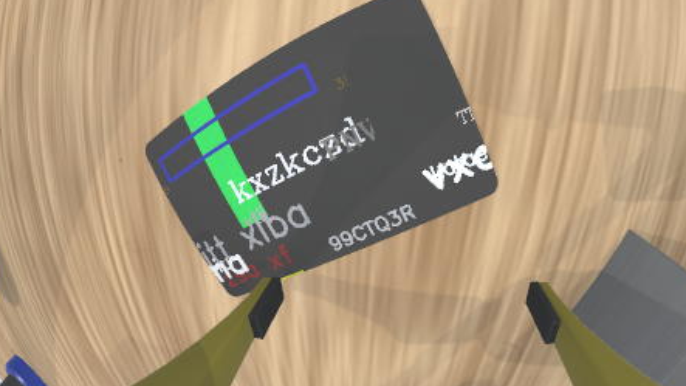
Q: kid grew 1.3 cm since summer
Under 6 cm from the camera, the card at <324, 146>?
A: No.
